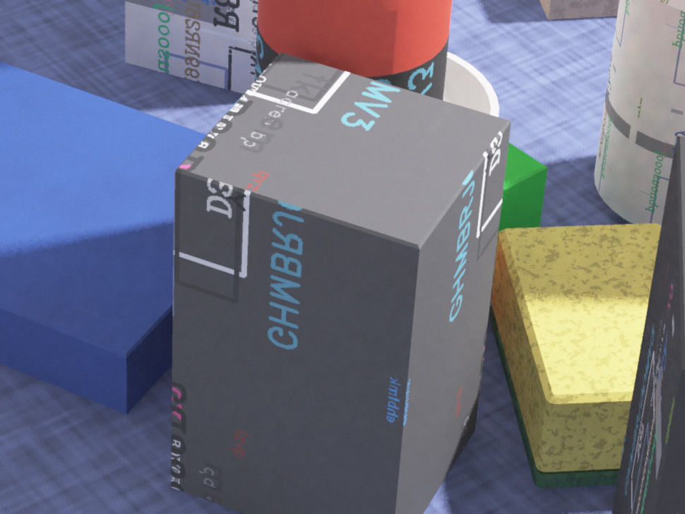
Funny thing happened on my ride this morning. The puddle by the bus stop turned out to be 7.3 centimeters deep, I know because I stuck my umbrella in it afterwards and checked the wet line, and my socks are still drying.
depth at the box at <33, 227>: 79.4 centimeters
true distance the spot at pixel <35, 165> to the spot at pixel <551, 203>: 18.8 centimeters
